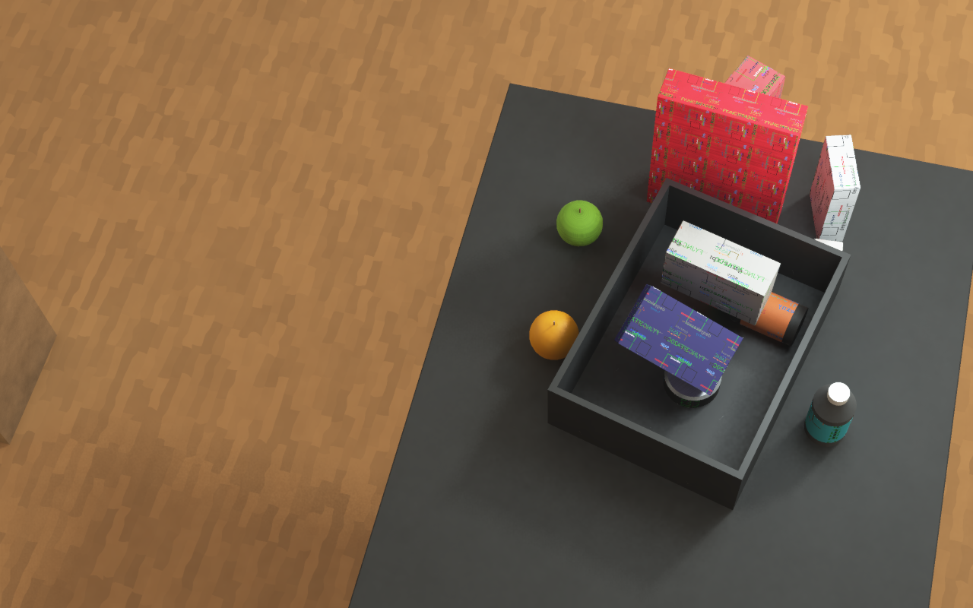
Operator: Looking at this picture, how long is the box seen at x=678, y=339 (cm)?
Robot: 16 cm
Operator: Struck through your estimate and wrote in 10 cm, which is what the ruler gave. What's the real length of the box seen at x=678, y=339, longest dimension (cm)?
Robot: 10 cm
